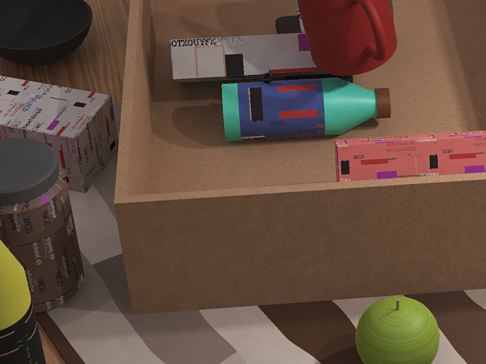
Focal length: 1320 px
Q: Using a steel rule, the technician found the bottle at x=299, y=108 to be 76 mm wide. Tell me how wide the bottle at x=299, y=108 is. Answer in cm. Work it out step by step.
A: True size = 7.6 cm (given)
So the width is 7.6 cm.
